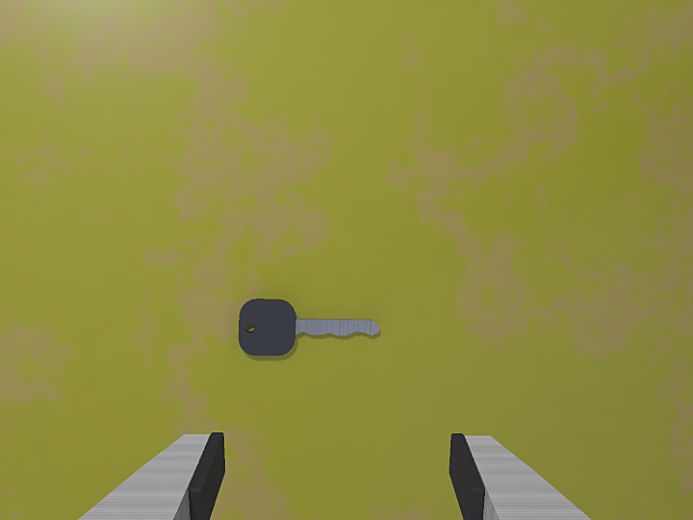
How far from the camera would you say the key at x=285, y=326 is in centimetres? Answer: Approximately 21.9 centimeters.
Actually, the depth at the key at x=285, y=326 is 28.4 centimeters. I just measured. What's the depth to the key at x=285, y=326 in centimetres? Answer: The answer is 28.4 centimeters.
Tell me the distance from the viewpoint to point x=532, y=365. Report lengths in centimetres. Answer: 31.9 centimeters.
